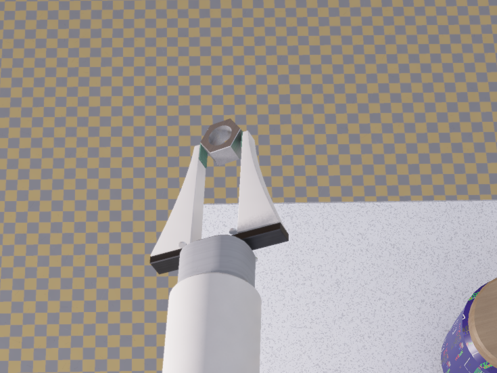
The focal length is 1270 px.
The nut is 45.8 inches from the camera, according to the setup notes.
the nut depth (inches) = 45.8
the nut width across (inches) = 1.4
